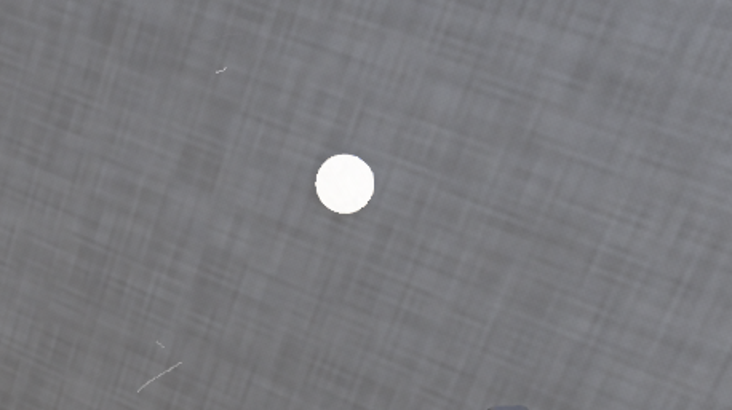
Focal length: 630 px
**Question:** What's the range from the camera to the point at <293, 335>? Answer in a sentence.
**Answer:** I'd estimate 0.208 m.

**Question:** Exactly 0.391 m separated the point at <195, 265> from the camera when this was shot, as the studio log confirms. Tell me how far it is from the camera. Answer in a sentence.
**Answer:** It's 0.391 m.

